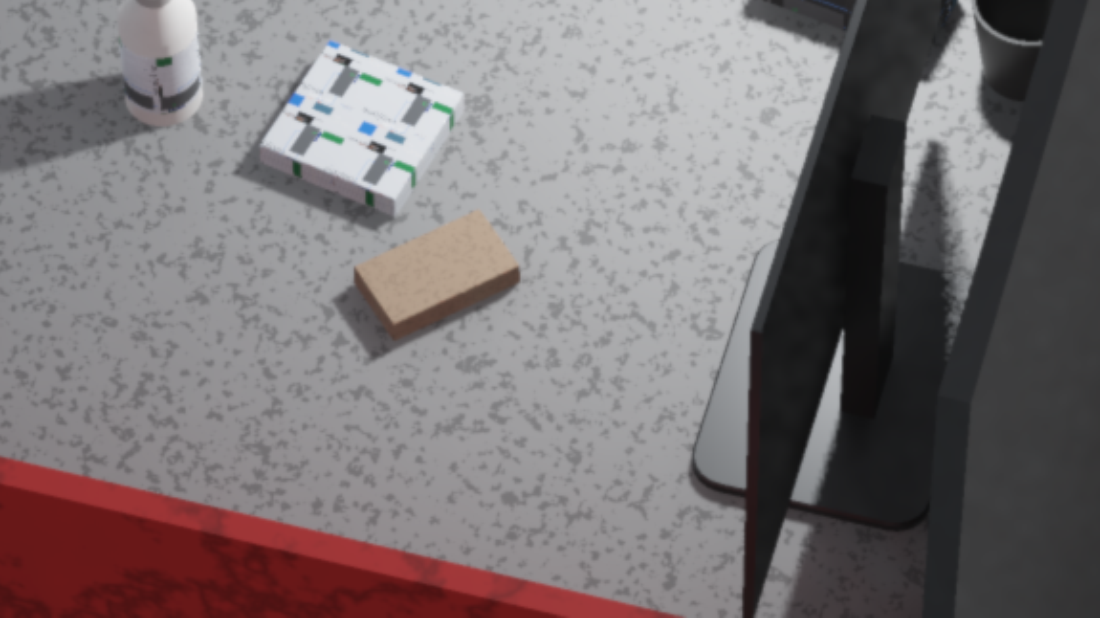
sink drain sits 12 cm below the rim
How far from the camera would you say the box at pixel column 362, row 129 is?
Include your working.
Physical size ≈ 11.4 cm
Edges: (291, 99), (433, 157)
Apparent size = √((433 - 291)² + (157 - 99)²) = 153 px
Focal length ≈ 6130 px
Distance = focal length × physical size / apparent size = 6130 × 11.4 / 153 = 456.7 cm
